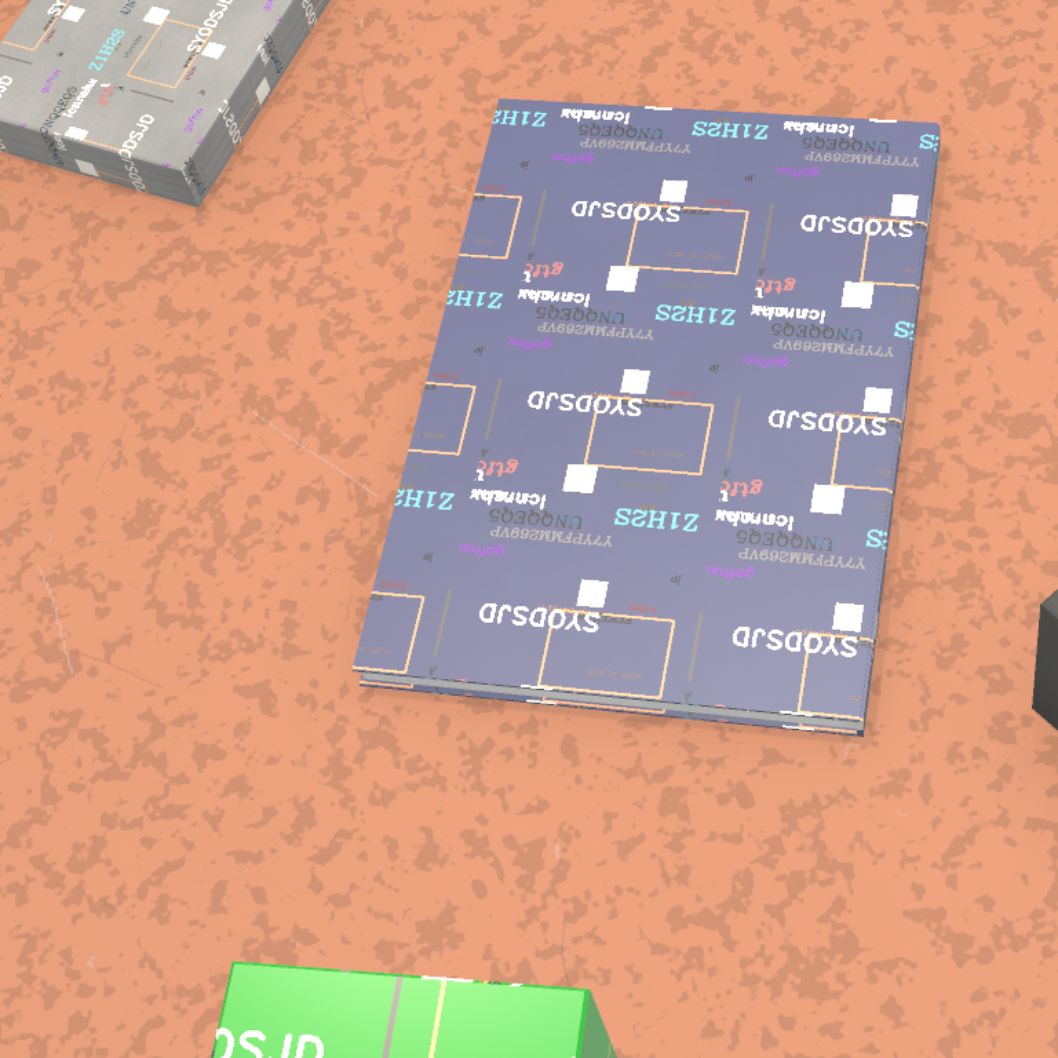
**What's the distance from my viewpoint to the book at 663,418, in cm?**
~72.2cm

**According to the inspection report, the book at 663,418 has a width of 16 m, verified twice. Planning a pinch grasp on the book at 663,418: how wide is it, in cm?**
I think there's been a mix-up: it looks like 15.7cm, not 16 m.

